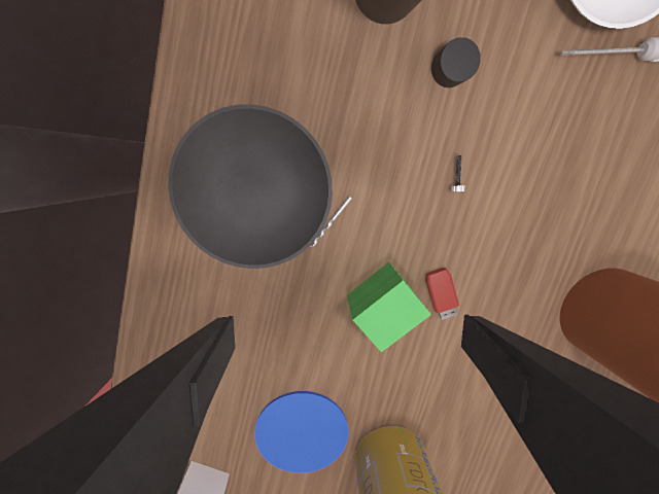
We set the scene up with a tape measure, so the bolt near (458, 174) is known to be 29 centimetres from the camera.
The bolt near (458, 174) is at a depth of 29 centimetres.
